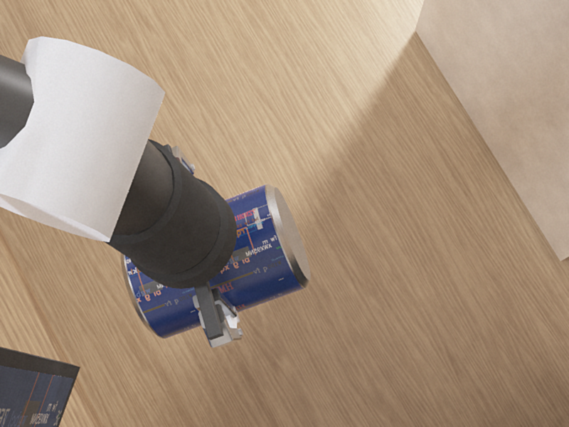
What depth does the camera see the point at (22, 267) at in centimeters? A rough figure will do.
169 centimeters
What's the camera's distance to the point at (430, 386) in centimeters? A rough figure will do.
165 centimeters
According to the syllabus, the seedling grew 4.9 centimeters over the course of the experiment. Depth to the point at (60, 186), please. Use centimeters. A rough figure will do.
44 centimeters
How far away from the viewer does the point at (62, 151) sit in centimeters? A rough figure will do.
44 centimeters
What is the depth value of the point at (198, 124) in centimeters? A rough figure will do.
174 centimeters
